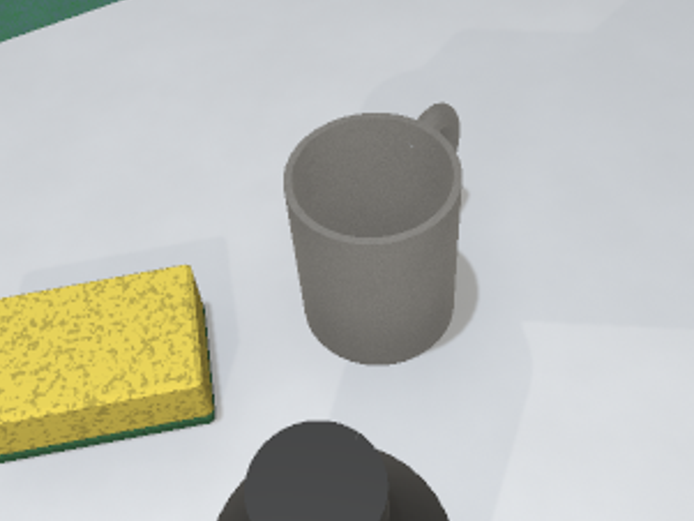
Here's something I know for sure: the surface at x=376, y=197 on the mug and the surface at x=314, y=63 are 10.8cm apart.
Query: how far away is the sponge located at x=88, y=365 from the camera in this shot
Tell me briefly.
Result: 25.7cm from the camera.
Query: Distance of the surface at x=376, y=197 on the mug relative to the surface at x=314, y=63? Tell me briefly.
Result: It's 10.8cm.
